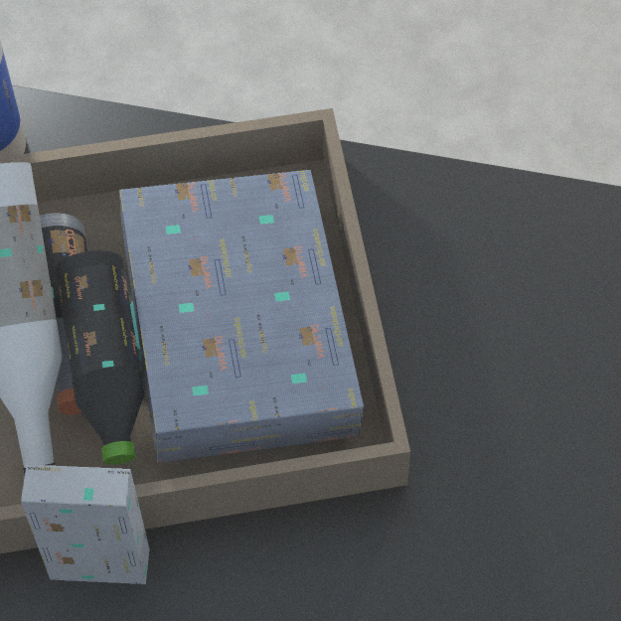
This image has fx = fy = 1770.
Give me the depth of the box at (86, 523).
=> 1.5 metres.
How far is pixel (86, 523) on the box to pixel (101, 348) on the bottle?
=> 0.2 metres.
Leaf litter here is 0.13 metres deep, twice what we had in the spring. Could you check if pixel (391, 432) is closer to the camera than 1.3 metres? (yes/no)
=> No.
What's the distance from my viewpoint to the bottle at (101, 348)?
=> 1.7 metres.
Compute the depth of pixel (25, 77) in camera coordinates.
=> 3 metres.
